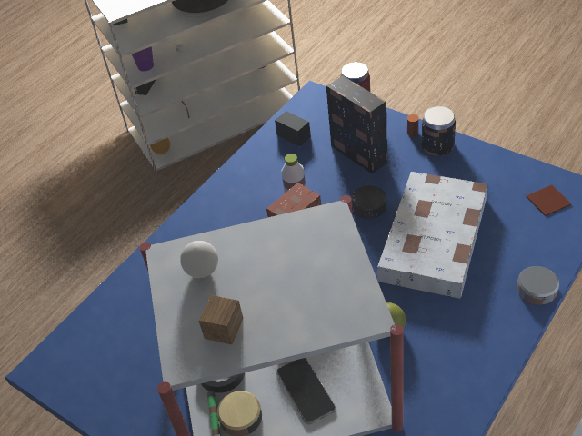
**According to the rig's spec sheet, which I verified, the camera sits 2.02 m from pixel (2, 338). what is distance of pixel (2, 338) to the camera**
The camera is 2.02 m from pixel (2, 338).

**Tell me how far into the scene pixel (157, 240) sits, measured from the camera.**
1.44 m.

